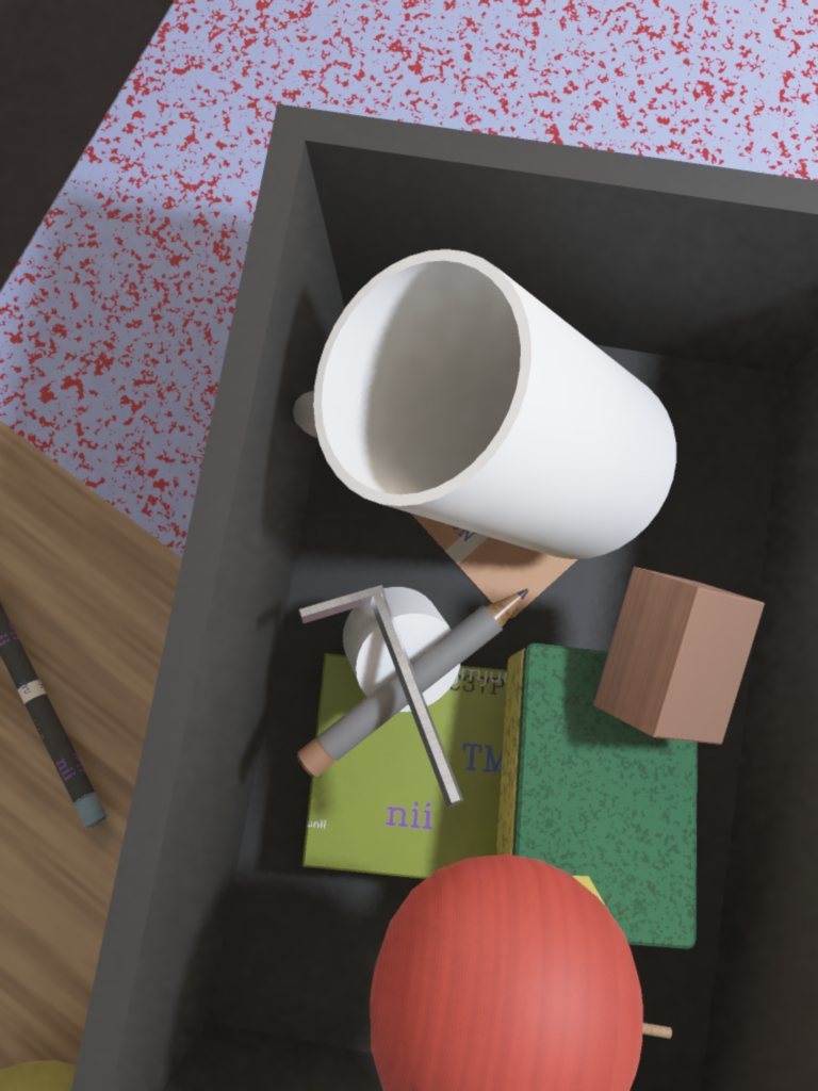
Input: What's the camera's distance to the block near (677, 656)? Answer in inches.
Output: About 10.1 inches from the camera.
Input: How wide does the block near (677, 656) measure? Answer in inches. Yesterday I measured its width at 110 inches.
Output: It looks closer to 1.5 inches, so I'd double-check that 110 inches.
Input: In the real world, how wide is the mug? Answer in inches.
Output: Somewhere near 2.6 inches.
